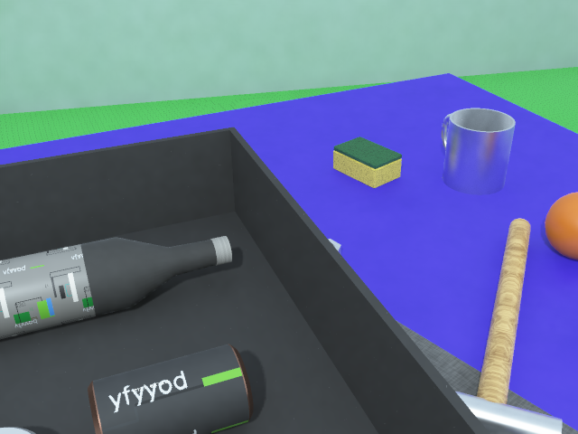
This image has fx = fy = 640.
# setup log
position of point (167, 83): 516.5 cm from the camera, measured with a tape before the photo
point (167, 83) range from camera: 516.5 cm
